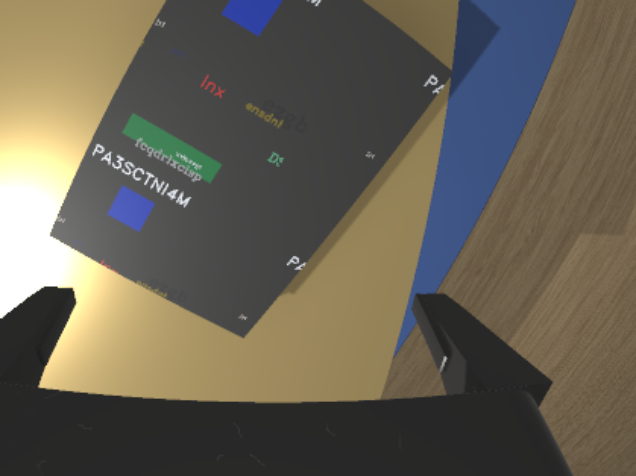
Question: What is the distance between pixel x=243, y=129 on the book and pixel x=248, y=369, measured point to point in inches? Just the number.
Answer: 7.5

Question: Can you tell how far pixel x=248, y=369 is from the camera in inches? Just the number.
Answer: 13.2

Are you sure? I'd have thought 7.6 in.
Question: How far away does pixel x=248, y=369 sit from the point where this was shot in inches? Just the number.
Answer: 13.2

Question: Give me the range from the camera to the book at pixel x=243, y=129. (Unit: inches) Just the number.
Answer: 8.7

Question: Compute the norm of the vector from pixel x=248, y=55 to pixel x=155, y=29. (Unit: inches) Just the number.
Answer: 1.8

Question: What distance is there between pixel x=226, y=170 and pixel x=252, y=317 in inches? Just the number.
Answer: 3.8

